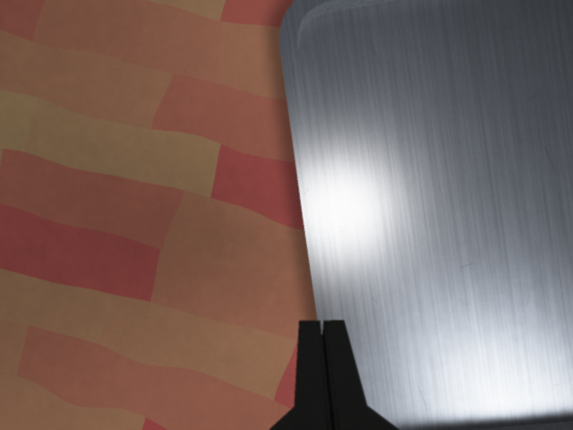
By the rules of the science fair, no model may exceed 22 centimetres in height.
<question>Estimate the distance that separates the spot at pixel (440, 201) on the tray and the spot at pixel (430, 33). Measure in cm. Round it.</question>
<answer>7 centimetres</answer>
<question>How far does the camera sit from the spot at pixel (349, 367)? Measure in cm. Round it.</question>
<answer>9 centimetres</answer>
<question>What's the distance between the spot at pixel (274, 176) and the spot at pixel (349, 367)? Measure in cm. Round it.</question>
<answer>10 centimetres</answer>
